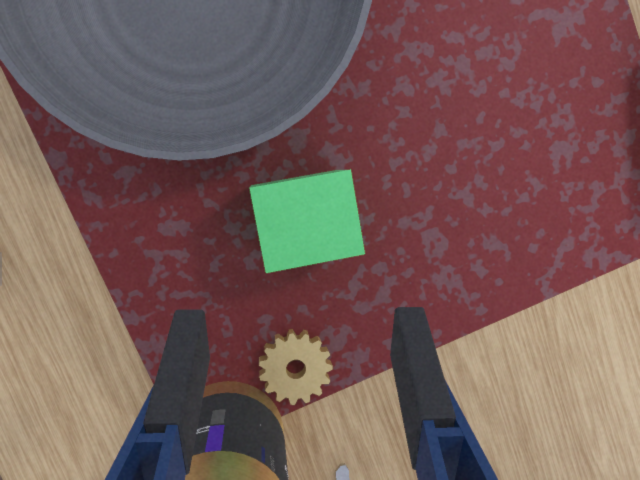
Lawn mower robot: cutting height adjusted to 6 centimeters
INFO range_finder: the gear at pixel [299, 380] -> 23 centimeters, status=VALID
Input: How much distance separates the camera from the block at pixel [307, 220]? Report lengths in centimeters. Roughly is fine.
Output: 19
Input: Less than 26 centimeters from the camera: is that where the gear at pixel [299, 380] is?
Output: yes
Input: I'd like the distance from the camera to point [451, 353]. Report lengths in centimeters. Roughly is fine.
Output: 24
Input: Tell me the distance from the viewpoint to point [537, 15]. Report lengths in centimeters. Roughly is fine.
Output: 23
